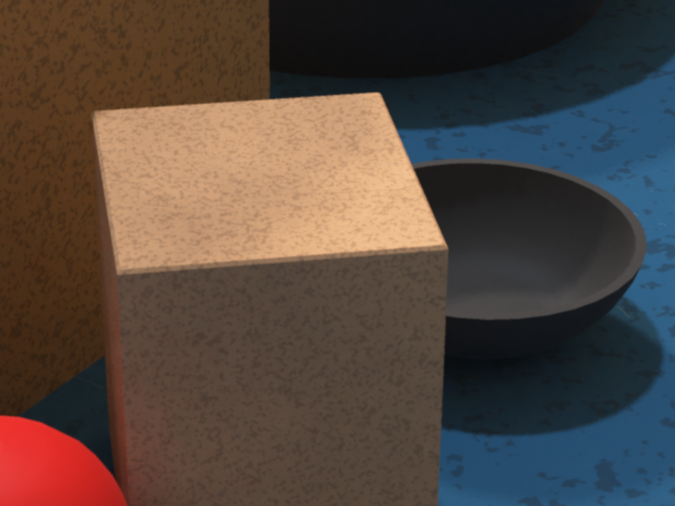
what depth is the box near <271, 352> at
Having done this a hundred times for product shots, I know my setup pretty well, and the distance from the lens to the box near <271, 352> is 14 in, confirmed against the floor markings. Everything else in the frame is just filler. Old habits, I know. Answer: 14 in.
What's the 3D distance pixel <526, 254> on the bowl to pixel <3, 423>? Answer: 6.6 in.
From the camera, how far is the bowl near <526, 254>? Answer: 19.2 in.
